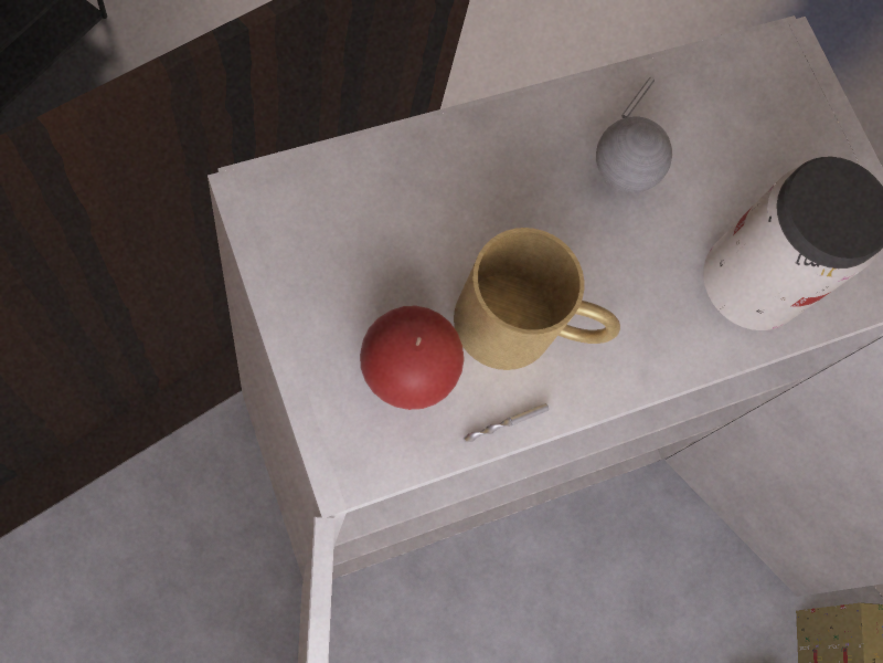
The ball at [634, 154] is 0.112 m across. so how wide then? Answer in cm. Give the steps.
Real span = 11.2 cm (as stated)
No estimate is needed, so the answer is 11.2 cm.
